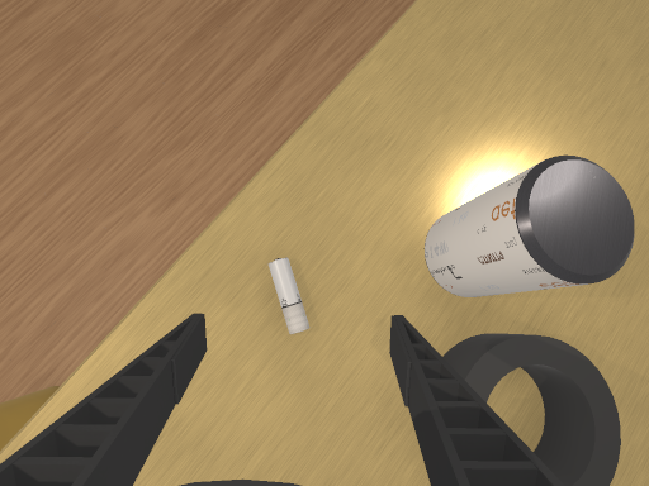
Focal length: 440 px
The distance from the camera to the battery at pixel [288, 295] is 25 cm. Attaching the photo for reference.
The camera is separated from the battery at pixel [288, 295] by 25 cm.
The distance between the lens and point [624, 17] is 35 cm.
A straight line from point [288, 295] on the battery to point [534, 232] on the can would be 13 cm long.
